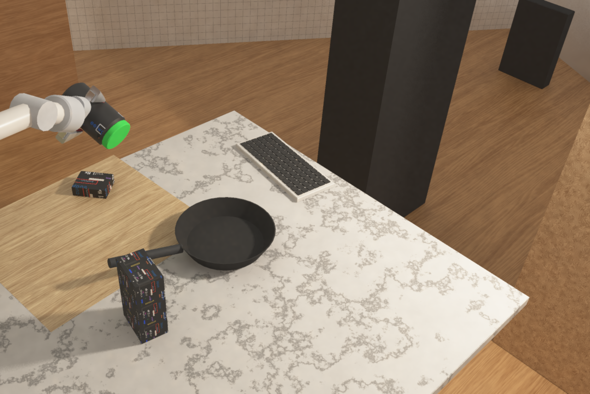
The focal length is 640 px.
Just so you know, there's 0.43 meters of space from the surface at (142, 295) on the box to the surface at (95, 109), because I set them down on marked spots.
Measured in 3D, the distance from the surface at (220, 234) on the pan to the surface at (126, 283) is 0.37 meters.
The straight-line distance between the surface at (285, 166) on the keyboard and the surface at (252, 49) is 2.59 meters.
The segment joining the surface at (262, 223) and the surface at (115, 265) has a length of 0.38 meters.
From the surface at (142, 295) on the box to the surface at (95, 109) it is 0.43 meters.
